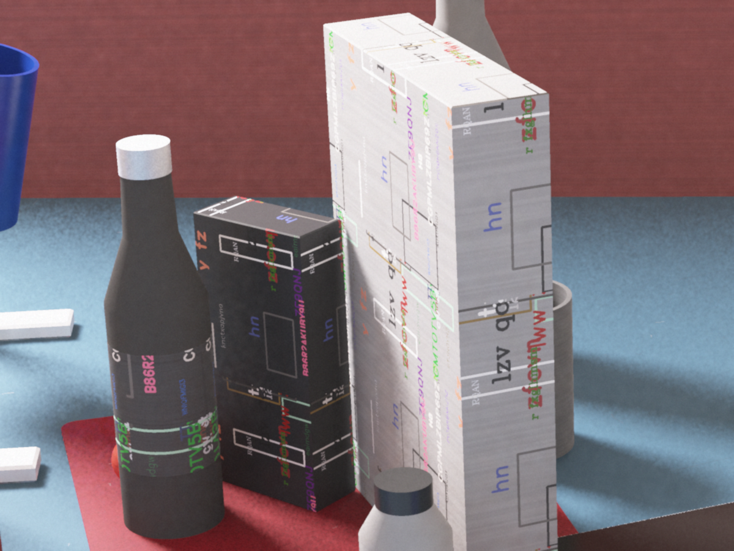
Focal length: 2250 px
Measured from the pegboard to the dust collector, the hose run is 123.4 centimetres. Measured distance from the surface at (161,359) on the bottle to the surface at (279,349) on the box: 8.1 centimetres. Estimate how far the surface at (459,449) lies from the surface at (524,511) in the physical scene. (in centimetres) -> 5.6 cm
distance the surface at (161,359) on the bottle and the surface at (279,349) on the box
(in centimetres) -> 8.1 cm
